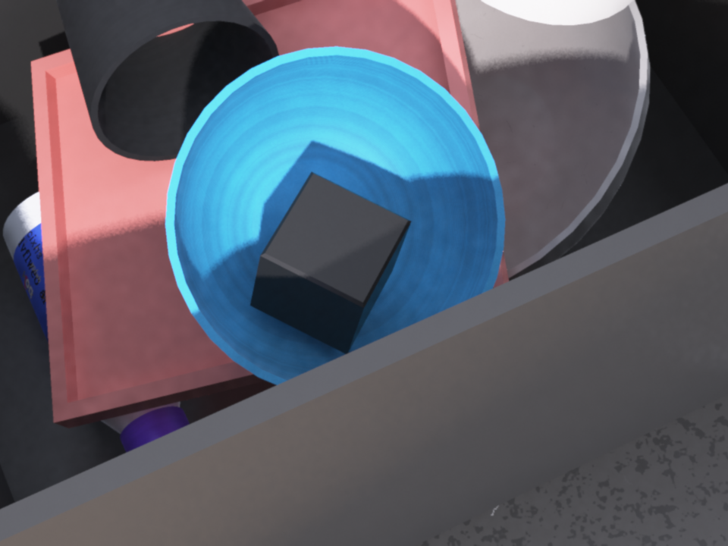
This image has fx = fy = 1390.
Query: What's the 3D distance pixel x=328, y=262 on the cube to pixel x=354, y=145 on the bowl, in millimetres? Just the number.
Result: 74
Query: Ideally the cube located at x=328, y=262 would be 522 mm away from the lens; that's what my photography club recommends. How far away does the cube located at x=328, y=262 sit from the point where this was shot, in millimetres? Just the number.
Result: 492
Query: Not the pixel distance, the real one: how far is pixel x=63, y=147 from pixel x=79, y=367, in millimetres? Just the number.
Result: 106
